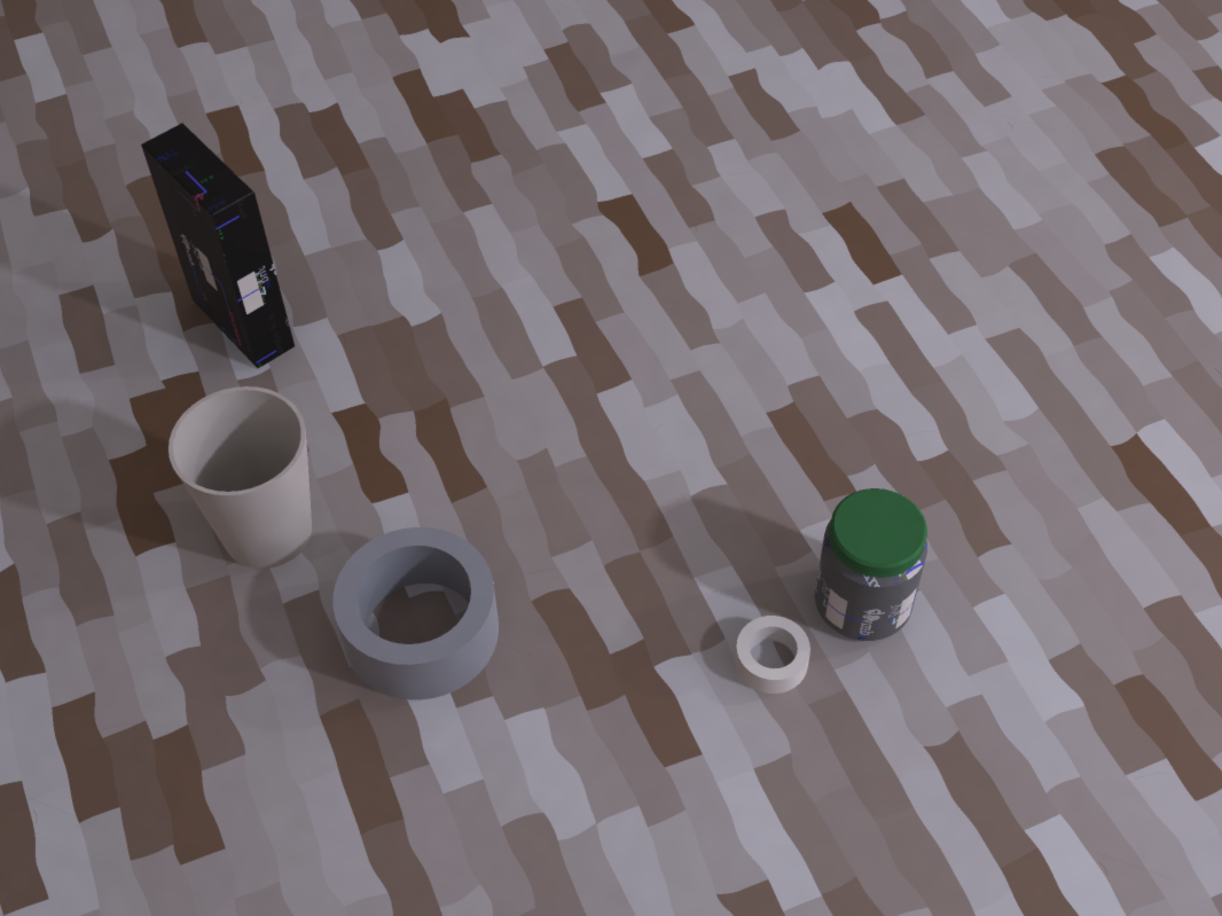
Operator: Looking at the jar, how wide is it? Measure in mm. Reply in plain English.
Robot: Looks like 64 millimeters.
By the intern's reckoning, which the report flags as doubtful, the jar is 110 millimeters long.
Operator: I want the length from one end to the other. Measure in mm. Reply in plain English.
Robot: Roughly 105 millimeters.
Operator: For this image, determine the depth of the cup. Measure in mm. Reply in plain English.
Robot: 1138 millimeters or so.
